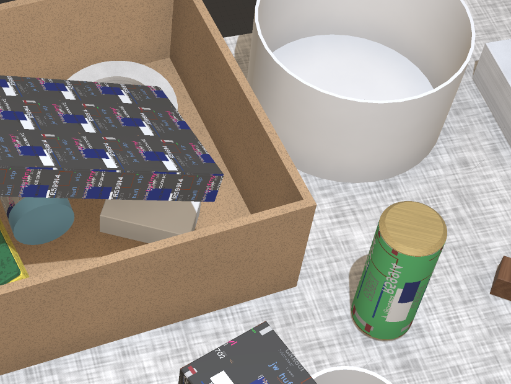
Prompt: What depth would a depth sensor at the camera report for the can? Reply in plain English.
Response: Somewhere near 93.4 cm.

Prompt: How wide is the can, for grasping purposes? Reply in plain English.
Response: 5.1 cm, roughly.

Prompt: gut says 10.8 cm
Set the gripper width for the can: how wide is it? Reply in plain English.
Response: I'd estimate 5.1 cm.

